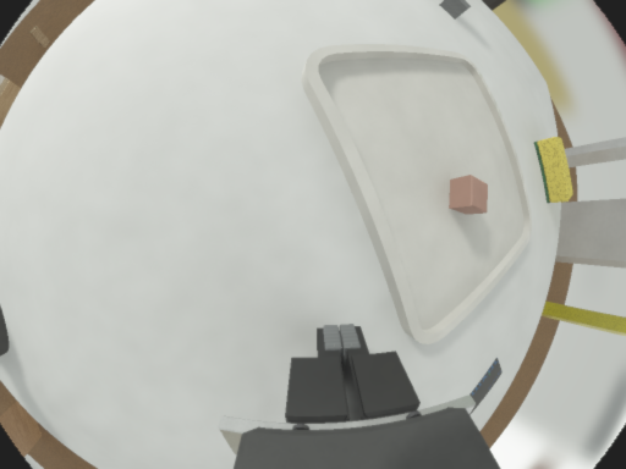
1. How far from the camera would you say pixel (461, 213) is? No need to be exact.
0.15 metres
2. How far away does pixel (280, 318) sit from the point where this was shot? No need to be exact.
0.12 metres
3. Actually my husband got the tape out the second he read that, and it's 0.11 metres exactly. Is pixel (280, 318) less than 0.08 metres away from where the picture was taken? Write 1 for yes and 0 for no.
0
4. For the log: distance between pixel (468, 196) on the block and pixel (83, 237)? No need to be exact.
0.23 metres
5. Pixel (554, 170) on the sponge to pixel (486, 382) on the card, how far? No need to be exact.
0.28 metres
